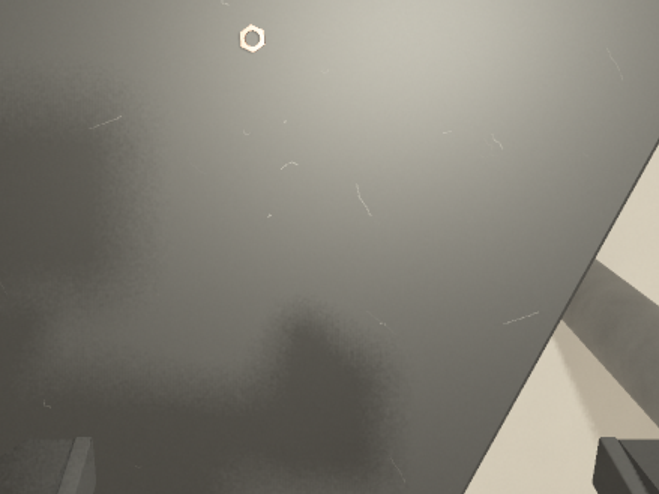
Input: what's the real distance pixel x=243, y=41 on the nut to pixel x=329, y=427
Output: ~0.172 m
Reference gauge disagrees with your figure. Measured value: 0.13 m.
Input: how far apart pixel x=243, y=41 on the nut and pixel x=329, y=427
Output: 0.13 m
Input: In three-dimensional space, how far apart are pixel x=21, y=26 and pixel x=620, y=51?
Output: ~0.186 m
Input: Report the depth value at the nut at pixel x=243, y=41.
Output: ~0.27 m
